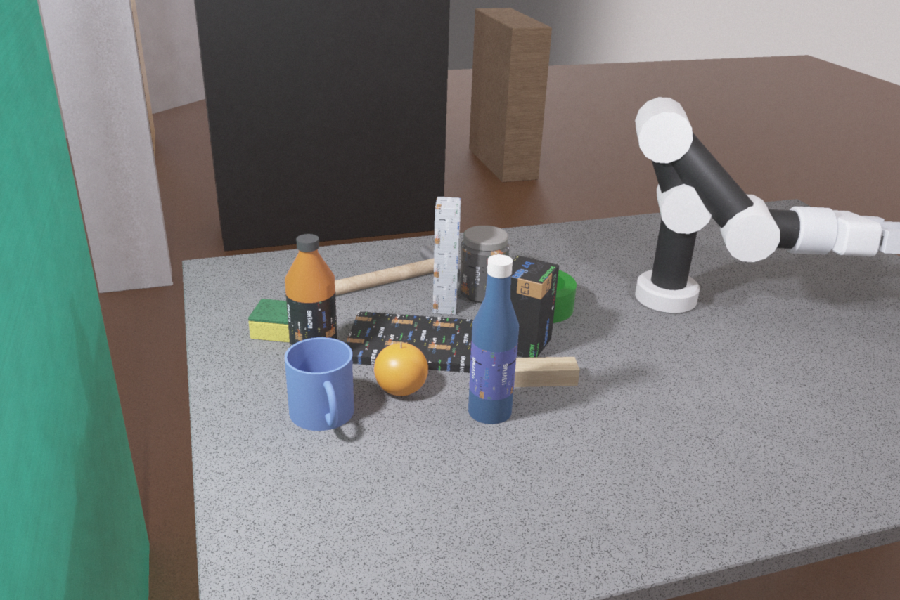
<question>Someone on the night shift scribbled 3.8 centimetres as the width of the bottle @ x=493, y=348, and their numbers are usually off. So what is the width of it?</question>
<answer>5.9 centimetres.</answer>
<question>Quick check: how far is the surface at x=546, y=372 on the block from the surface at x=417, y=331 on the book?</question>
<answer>22.4 centimetres.</answer>
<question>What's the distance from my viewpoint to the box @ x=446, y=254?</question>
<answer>128.3 centimetres.</answer>
